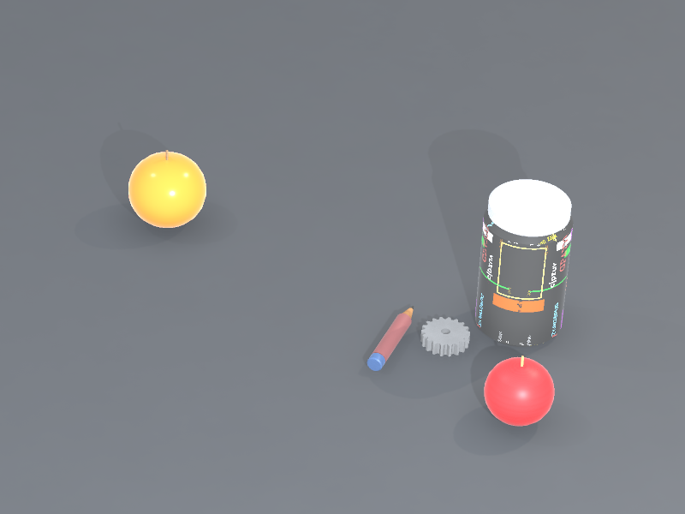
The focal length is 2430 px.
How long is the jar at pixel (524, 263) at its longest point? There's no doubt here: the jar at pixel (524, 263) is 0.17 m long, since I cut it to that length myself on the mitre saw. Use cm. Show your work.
Physical span ≈ 17.0 cm (as stated)
There's nothing to calculate: the length is 17.0 cm.
